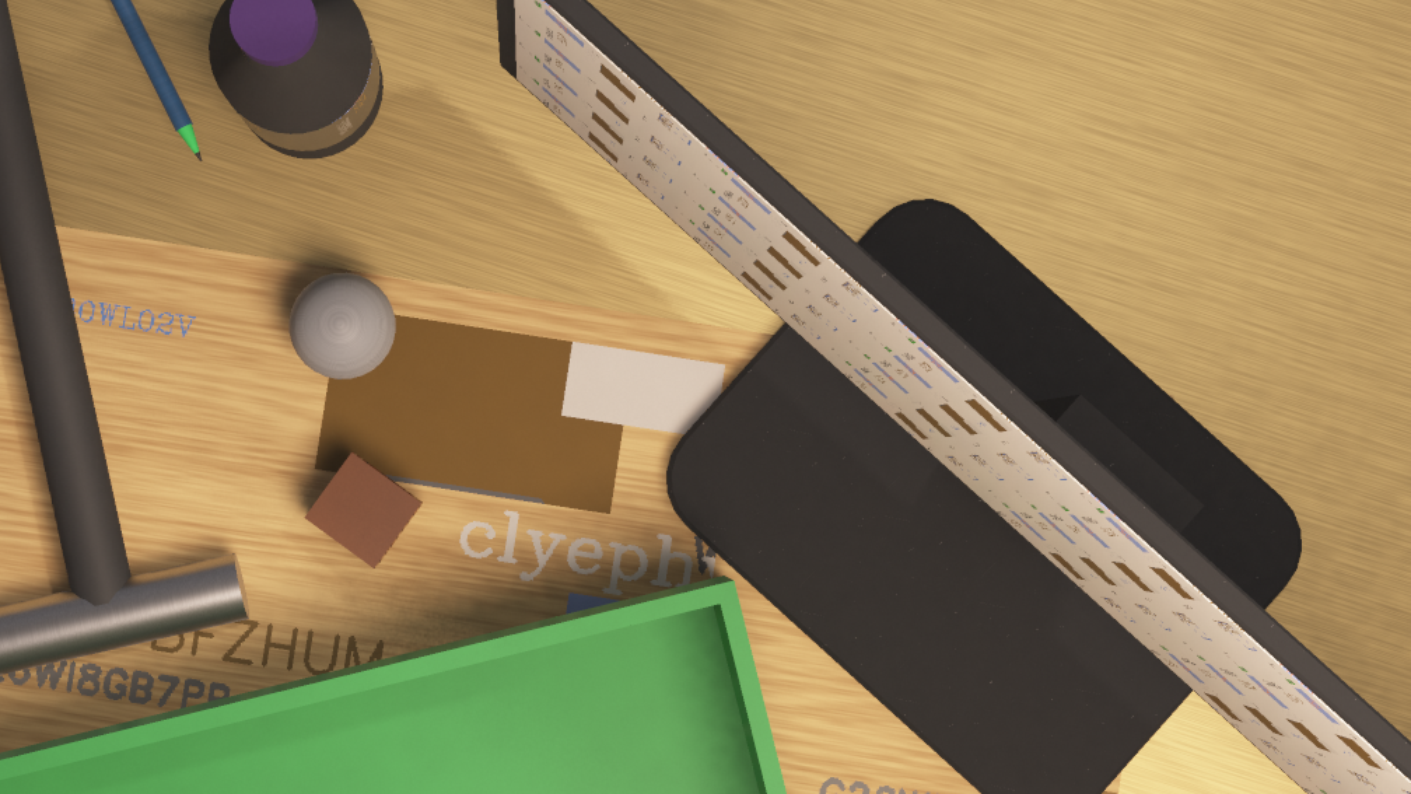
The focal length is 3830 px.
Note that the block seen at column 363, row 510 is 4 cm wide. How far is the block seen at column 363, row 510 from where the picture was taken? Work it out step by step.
Actual span ~ 4.0 cm, as given
Endpoints: (328, 484), (398, 535)
Span in pixels = sqrt((398 - 328)**2 + (535 - 484)**2) = 87 px
Distance = focal length * actual span / span in pixels = 3830 * 4.0 / 87 = 176.1 cm
